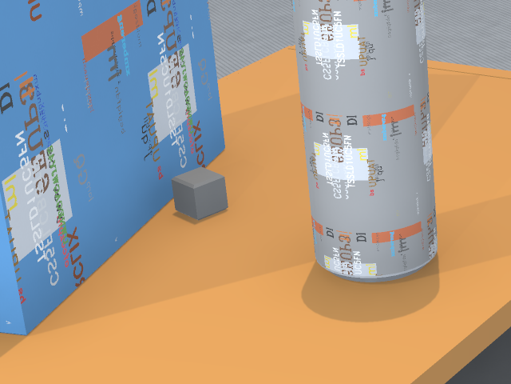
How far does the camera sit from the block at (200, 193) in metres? It's about 0.671 metres away.
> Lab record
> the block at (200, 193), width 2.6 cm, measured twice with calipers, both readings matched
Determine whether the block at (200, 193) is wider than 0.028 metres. nope
